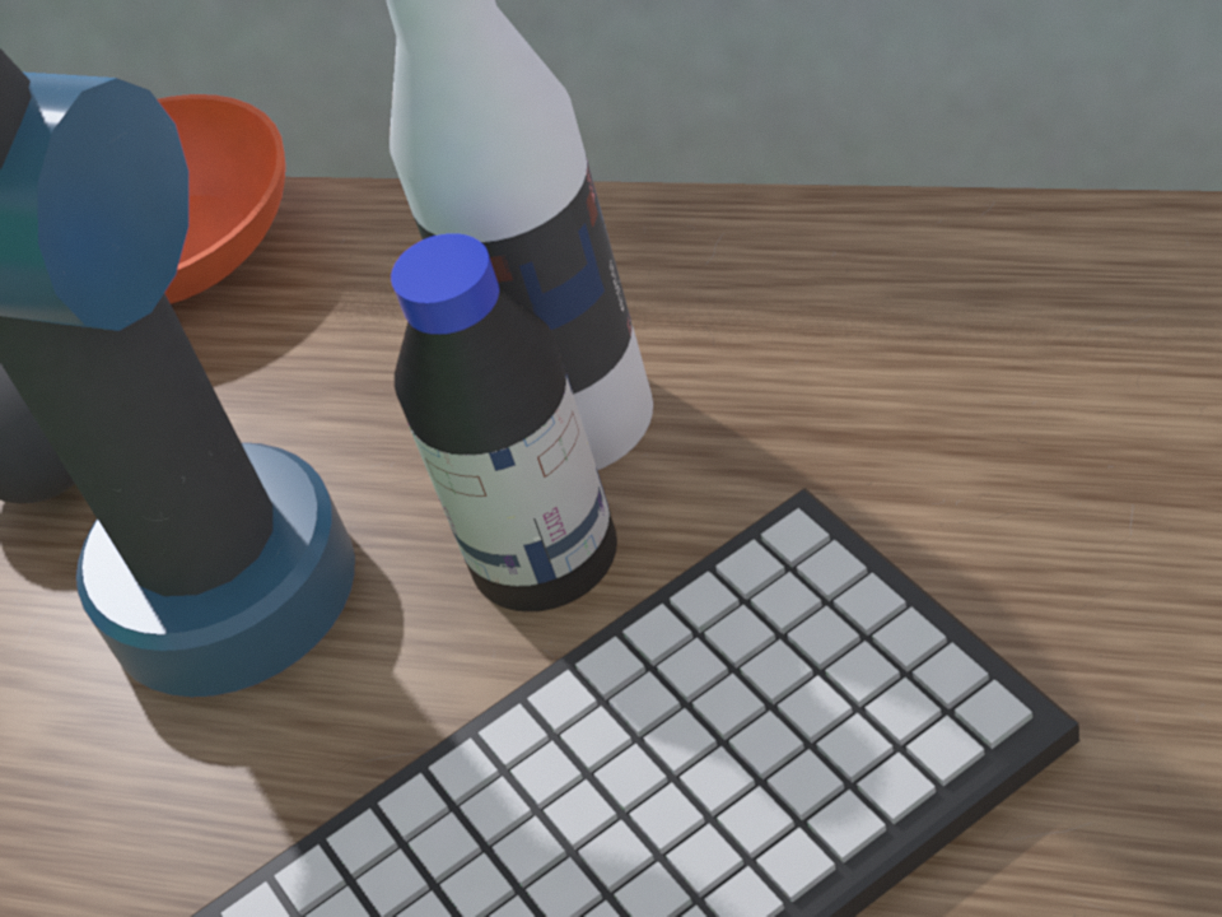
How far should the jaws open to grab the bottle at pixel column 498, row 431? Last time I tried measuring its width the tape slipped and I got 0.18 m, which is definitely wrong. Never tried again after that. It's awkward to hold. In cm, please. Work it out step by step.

Distance ~ 61.6 cm
Opposite edges: (418, 447), (572, 396)
Size in the image = sqrt((572 - 418)**2 + (447 - 396)**2) = 162 px
Focal length ~ 1950 px
True size = distance * size in the image / focal length = 61.6 * 162 / 1950 = 5.1 cm
